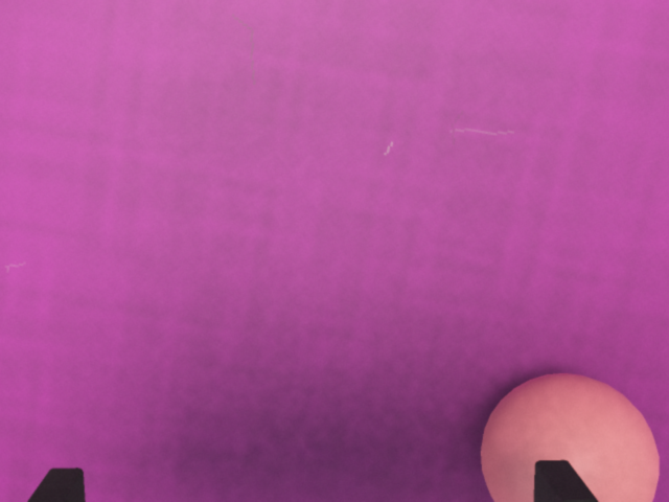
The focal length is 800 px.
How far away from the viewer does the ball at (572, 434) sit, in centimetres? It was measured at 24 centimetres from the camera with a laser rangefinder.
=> 24
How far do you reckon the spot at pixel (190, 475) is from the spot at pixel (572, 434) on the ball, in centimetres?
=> 13.7
